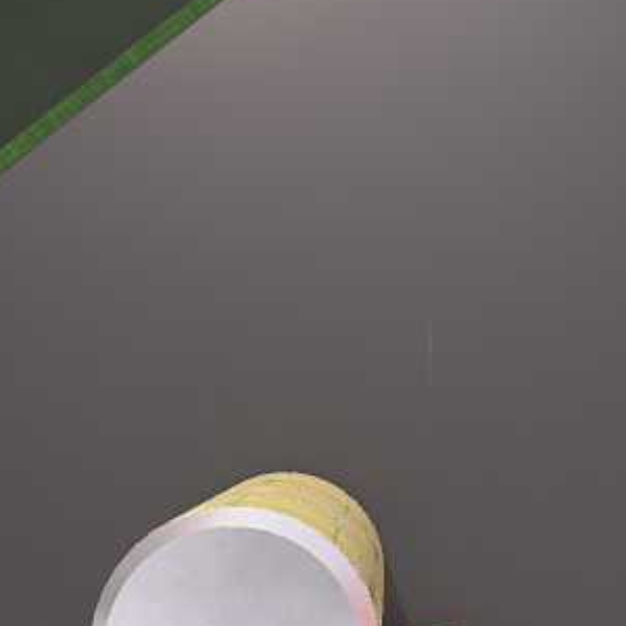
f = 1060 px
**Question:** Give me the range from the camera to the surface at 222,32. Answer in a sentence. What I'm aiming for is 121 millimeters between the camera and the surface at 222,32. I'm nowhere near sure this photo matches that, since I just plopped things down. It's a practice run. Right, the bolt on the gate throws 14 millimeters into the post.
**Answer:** Relative to the camera, the surface at 222,32 sits at a depth of 370 millimeters.

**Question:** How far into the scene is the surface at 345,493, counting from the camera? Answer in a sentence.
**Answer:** The surface at 345,493 sits 347 millimeters from the camera.

